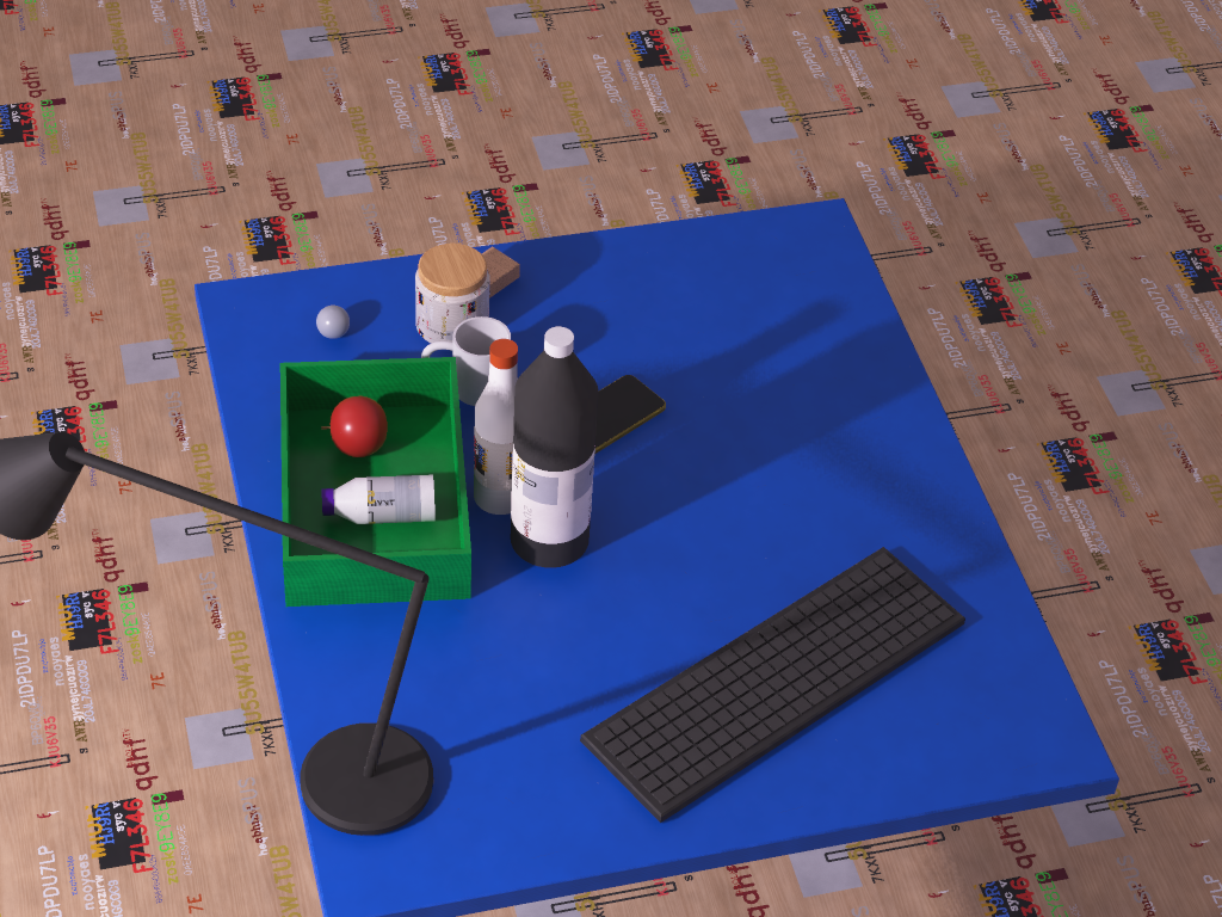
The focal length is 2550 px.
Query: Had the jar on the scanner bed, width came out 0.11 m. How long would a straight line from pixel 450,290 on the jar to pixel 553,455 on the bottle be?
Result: about 0.48 m
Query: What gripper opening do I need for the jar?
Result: 0.11 m
